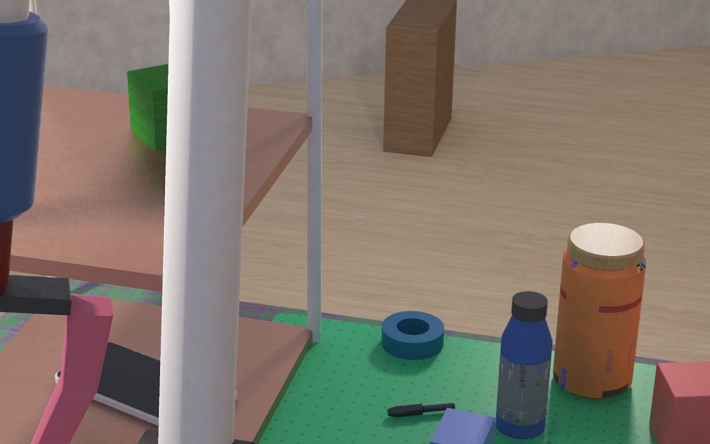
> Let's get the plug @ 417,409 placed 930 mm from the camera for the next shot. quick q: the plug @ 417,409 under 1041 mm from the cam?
no
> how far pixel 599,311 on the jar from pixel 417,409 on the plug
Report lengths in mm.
182 mm
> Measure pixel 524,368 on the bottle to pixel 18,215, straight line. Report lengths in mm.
775 mm
